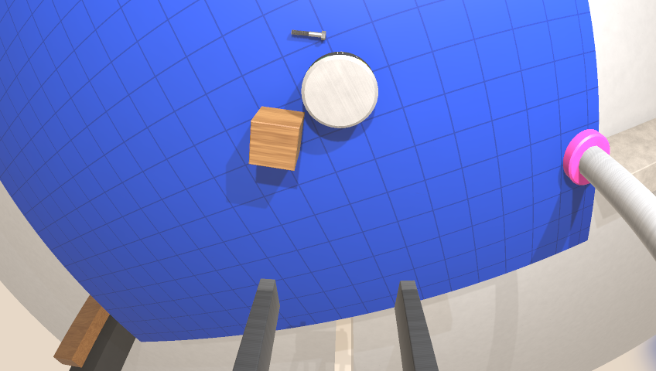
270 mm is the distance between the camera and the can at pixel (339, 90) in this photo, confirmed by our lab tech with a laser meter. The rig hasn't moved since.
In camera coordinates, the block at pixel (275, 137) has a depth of 279 mm.
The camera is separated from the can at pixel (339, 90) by 270 mm.
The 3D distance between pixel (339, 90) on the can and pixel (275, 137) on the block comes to 70 mm.
